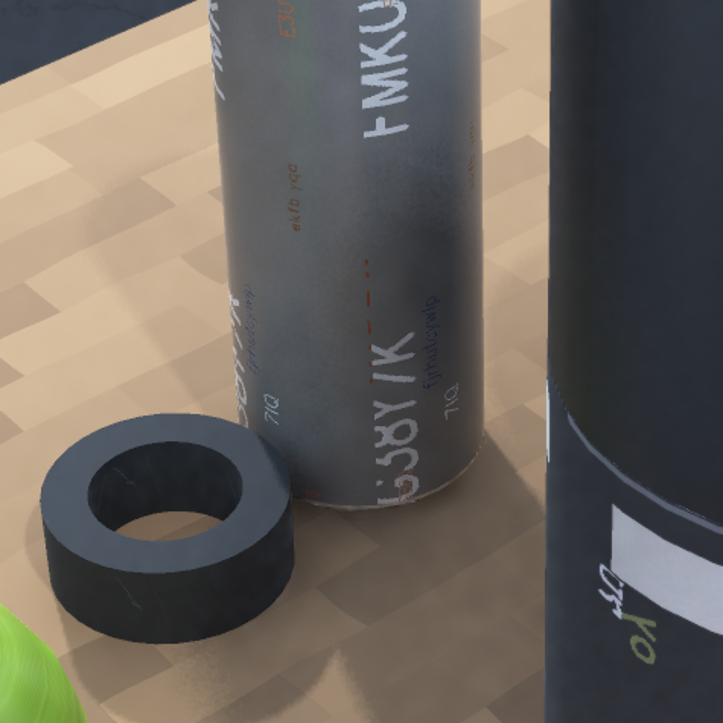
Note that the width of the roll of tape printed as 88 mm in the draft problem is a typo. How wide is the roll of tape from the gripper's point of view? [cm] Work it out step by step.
Depth ≈ 58.0 cm
Opposite edges: (44, 539), (291, 518)
Size in the image = √((291 − 44)² + (539 − 518)²) = 248 px
Focal length ≈ 2870 px
Real size = depth × size in the image ÷ focal length = 58.0 × 248 ÷ 2870 = 5.0 cm
